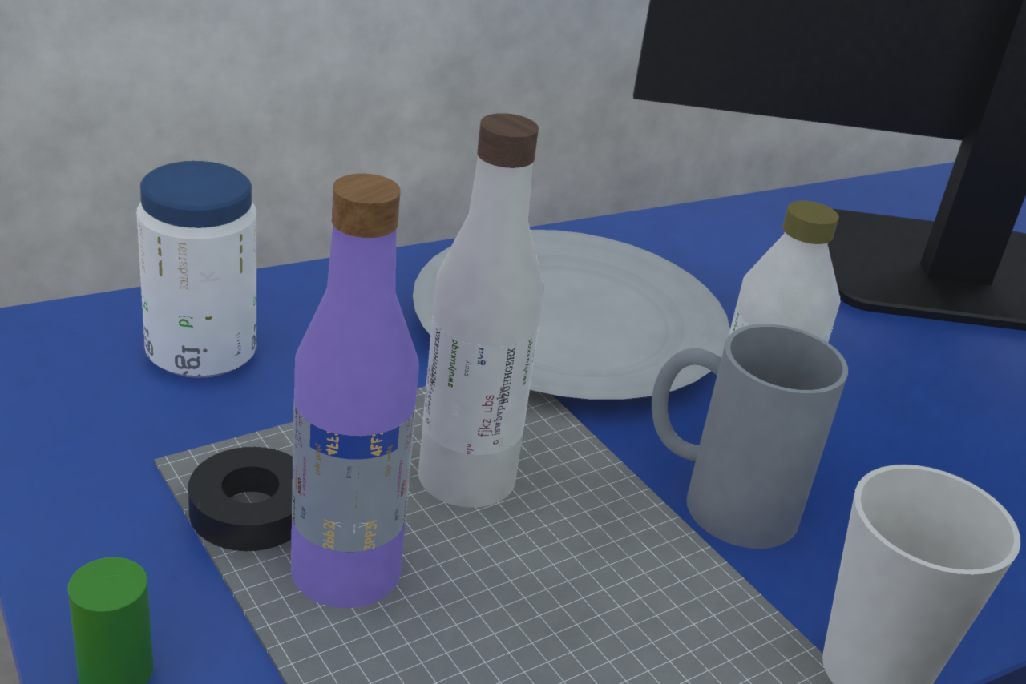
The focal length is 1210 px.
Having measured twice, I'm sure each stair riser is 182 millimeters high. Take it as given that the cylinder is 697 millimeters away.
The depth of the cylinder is 697 millimeters.
